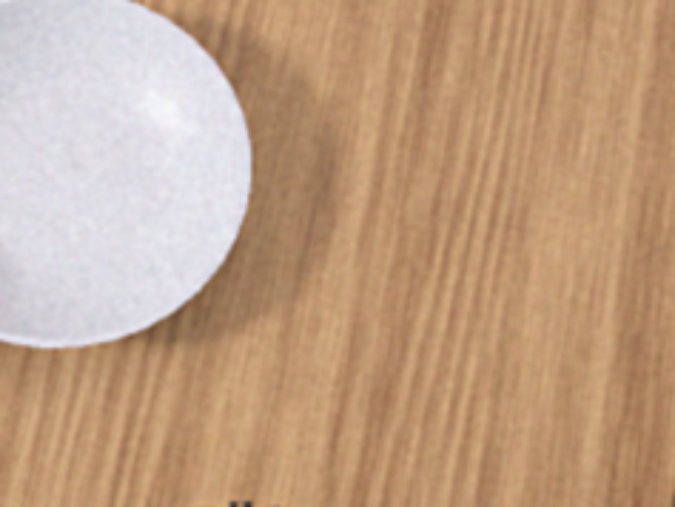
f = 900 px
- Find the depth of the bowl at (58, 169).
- 406 mm.
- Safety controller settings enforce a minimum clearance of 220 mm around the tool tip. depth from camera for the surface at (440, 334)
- 418 mm.
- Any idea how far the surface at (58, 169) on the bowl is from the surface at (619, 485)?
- 292 mm.
